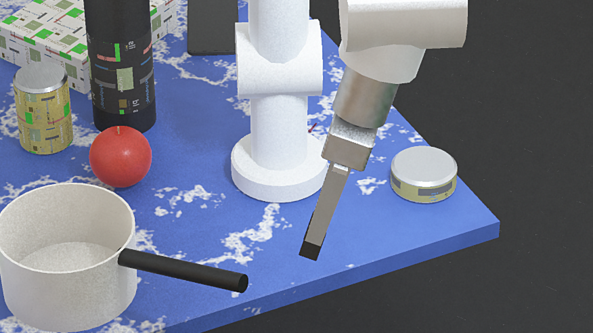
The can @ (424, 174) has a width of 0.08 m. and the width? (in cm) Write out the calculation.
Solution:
Real span ≈ 8.0 cm (given)
No estimate is needed, so the answer is 8.0 cm.
